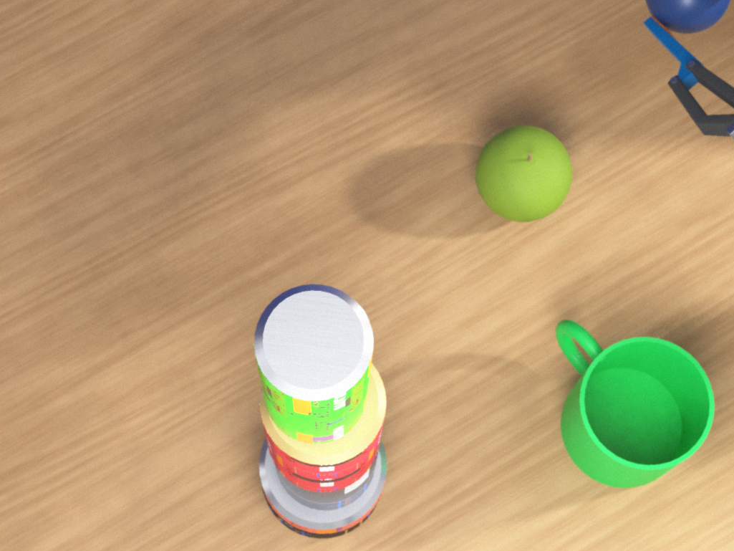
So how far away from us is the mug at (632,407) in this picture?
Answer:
118.7 centimeters
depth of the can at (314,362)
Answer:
73.8 centimeters
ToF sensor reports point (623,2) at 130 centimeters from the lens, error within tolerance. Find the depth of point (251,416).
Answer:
121.2 centimeters
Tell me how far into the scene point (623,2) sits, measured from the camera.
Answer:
130 centimeters
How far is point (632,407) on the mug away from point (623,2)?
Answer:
31.8 centimeters
